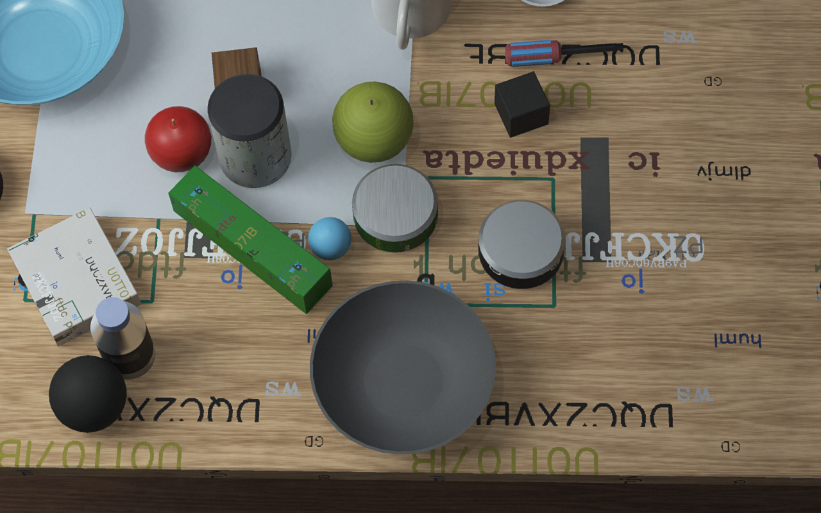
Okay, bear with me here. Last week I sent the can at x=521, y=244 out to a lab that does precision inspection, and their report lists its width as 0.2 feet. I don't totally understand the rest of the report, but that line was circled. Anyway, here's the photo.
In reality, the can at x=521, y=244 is 0.2 feet wide.
